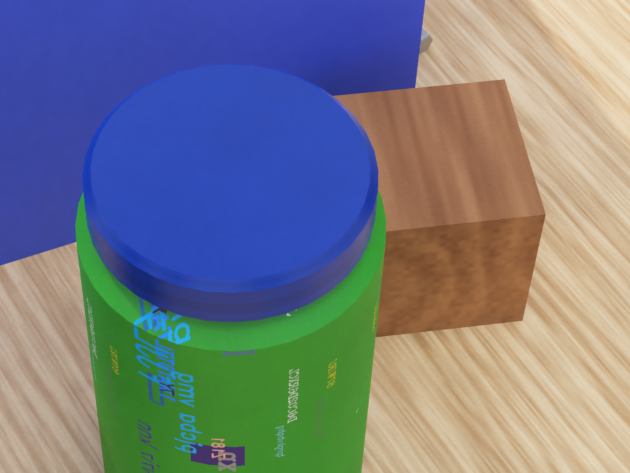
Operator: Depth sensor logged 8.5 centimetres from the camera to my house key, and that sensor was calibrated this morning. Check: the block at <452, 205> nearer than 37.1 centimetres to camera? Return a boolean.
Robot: false
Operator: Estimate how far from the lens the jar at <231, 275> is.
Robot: 37.7 centimetres
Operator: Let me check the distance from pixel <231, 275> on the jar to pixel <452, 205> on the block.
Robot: 14.9 centimetres
